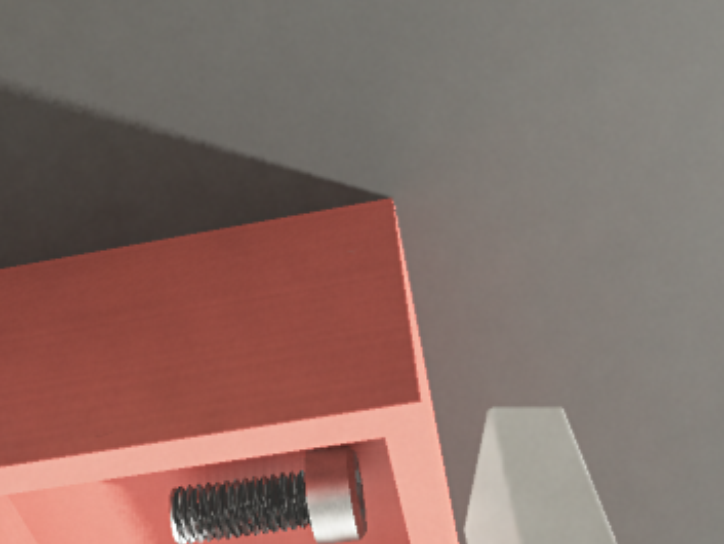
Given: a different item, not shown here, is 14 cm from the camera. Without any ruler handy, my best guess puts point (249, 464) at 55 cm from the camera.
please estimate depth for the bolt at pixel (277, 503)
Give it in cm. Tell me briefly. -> About 26.6 centimeters from the camera.
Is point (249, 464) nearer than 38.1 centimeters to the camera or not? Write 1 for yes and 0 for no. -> 1
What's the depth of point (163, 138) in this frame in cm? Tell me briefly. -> Approximately 21.7 centimeters.
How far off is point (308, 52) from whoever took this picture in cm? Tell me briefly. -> Estimated at 20.7 centimeters.
